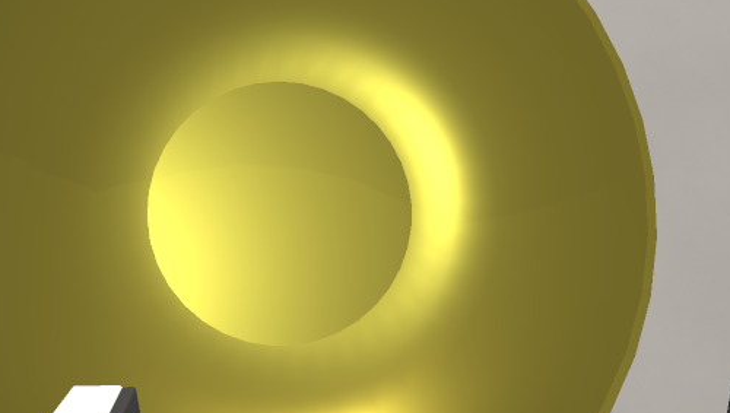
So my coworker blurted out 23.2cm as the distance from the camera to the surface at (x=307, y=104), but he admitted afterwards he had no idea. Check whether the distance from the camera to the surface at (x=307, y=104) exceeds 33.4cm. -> No.
